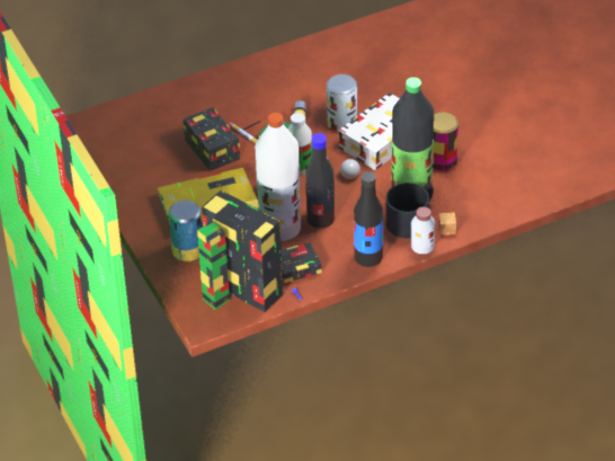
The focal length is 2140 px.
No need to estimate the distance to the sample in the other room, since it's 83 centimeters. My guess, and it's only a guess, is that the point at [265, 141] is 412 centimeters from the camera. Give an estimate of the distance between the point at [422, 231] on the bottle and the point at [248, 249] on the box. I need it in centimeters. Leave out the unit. 40
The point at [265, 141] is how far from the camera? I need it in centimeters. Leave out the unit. 437
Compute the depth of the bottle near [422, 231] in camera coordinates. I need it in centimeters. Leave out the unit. 445
